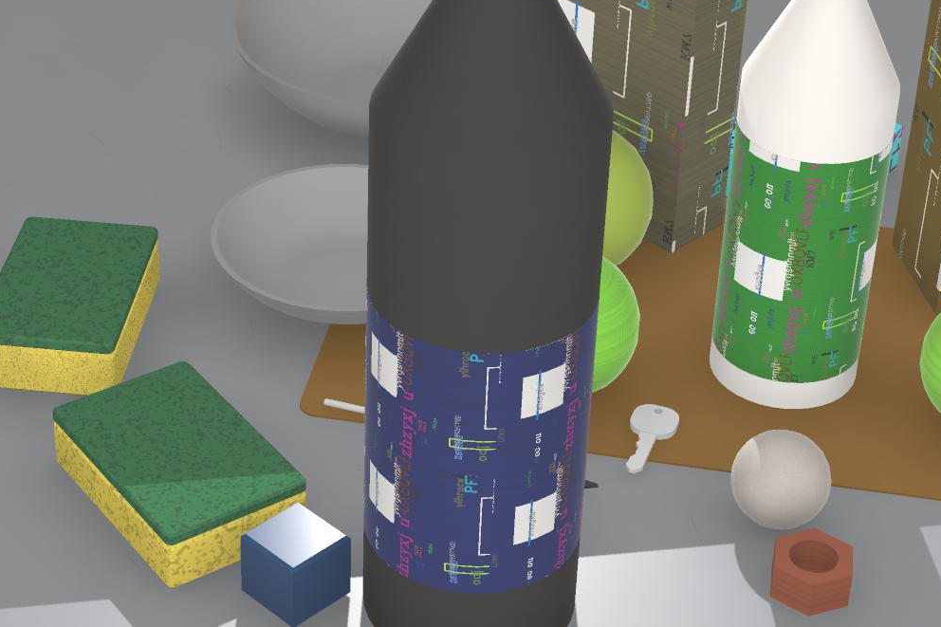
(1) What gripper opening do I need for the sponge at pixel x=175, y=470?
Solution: 7.3cm
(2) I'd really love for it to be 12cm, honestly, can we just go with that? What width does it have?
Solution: 7.3cm
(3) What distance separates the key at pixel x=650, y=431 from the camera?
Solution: 105.3cm
